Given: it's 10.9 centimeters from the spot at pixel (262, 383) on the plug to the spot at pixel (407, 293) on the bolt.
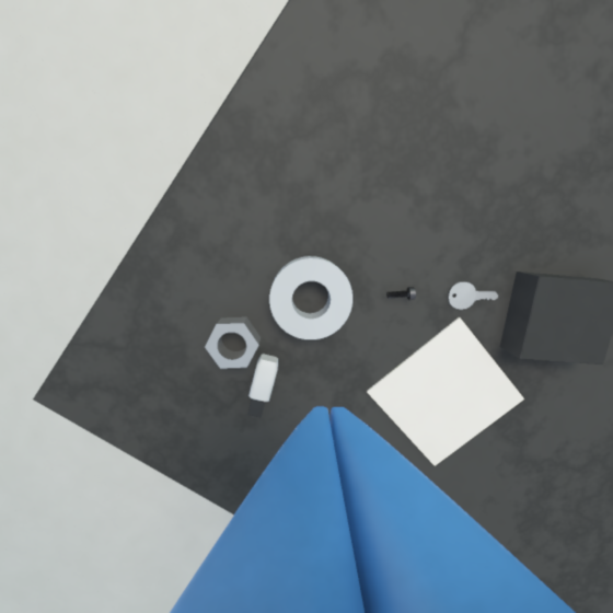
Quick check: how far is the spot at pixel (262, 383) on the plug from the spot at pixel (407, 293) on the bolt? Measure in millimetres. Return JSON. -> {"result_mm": 109}
